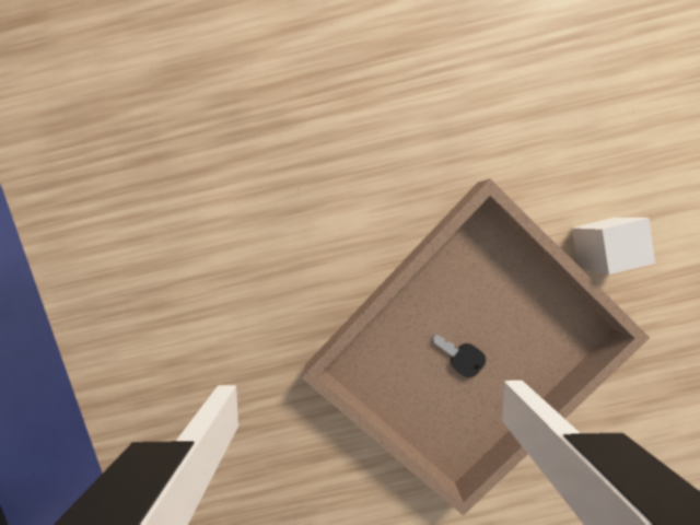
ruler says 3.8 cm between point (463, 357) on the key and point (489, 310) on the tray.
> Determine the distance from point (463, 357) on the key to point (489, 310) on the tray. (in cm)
3.8 cm
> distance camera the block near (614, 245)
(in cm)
21.3 cm
